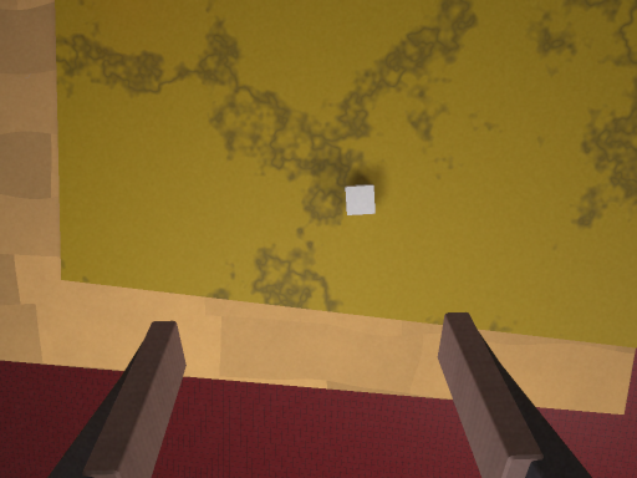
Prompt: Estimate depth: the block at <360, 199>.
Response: 35.7 centimeters, roughly.

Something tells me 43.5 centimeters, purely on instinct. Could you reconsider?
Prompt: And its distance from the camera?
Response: About 35.7 centimeters from the camera.

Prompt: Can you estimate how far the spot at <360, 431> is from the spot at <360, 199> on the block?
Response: roughly 99 centimeters

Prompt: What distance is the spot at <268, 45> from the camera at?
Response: It's about 36.6 centimeters away.

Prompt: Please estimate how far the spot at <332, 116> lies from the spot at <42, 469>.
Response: Looks like 149.3 centimeters.

